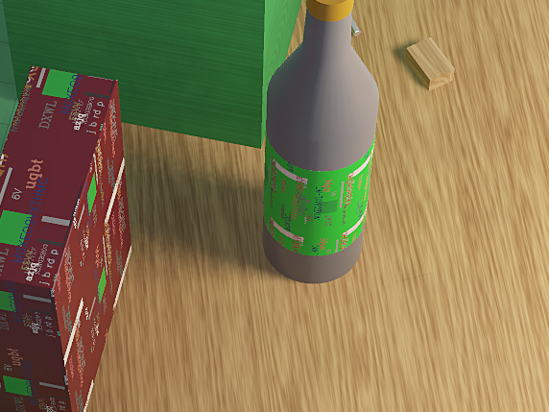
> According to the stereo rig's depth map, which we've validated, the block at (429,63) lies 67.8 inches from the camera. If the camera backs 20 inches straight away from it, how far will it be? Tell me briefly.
That comes to 87.8 inches.
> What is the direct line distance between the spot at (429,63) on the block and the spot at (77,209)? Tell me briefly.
I get 19.1 inches.
